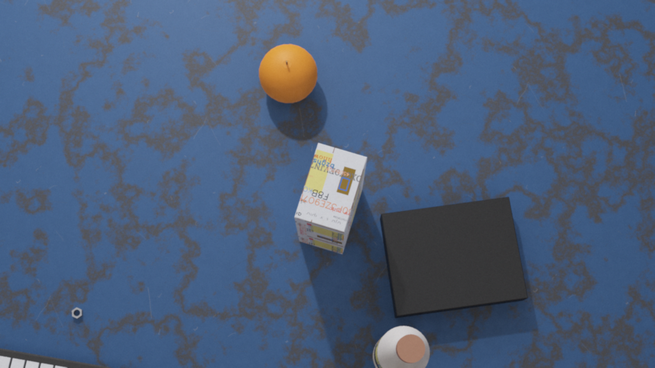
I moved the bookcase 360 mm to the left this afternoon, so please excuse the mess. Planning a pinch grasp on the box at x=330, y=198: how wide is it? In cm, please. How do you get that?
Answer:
Depth: about 103.4 cm
Edges: (303, 190), (356, 206)
Apparent size = sqrt((356 - 303)^2 + (206 - 190)^2) = 55 px
Focal length: about 880 px
Physical size = depth * apparent size / focal length = 103.4 * 55 / 880 = 6.5 cm
